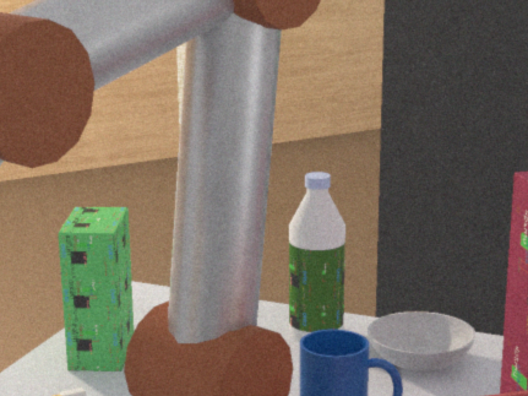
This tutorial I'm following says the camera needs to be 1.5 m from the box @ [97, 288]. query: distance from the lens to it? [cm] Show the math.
True span ~ 19.3 cm
Opposite edges: (92, 208), (100, 371)
Span in pixels = sqrt((100 - 92)**2 + (371 - 208)**2) = 163 px
Focal length ~ 1280 px
Depth = focal length * true span / span in pixels = 1280 * 19.3 / 163 = 151.6 cm
